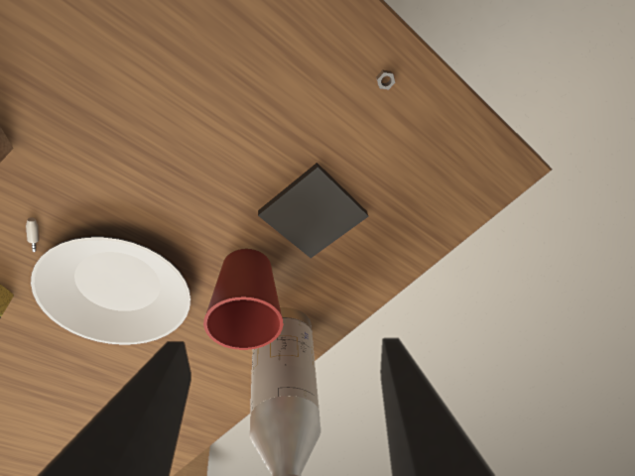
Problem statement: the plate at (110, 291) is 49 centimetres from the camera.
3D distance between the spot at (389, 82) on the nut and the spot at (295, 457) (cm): 33.3
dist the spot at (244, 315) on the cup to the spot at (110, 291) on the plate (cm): 14.6
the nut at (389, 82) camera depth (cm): 37.6
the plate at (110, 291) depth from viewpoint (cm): 49
